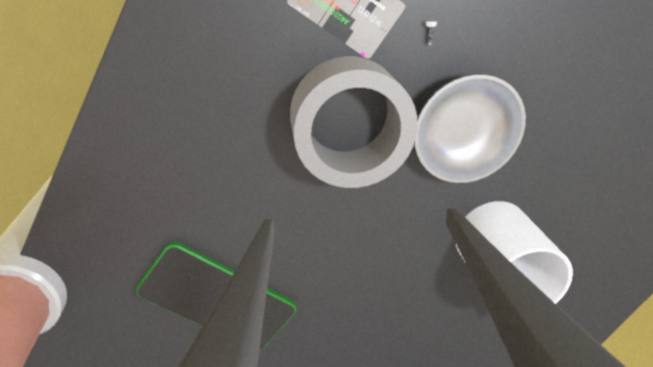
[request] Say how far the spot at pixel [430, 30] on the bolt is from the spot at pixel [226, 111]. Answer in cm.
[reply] around 18.9 cm
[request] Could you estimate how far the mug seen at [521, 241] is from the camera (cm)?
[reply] around 45.2 cm
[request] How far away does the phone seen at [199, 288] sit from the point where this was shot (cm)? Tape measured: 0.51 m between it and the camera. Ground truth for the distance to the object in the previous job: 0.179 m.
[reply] 51 cm
